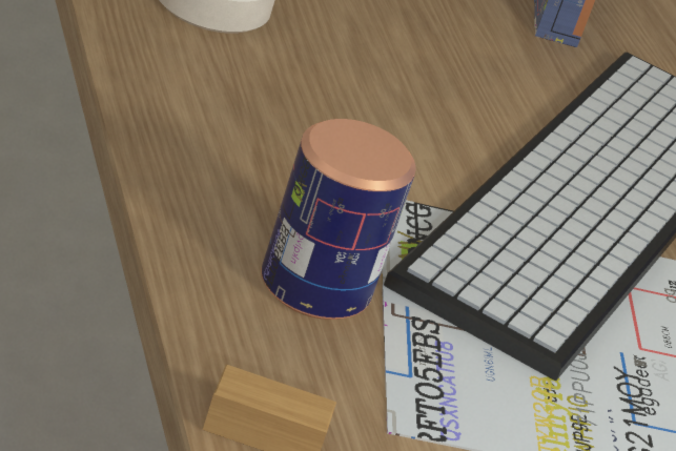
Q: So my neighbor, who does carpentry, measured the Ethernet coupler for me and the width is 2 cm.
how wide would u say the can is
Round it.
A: 7 cm
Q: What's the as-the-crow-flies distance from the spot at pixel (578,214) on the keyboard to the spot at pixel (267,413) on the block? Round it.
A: 37 cm
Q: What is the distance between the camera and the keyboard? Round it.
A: 151 cm
